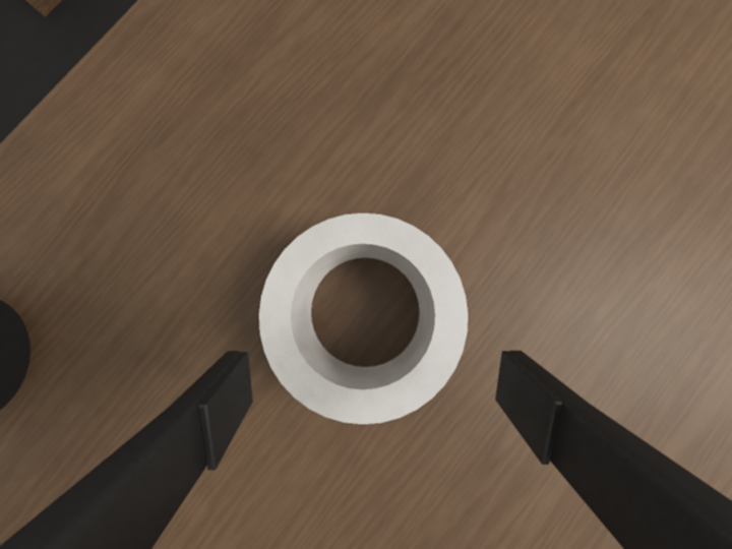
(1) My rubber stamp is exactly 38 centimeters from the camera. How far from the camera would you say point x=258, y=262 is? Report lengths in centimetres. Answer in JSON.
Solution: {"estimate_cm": 19.5}
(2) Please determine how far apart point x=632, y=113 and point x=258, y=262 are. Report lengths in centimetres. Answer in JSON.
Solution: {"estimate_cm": 29.5}
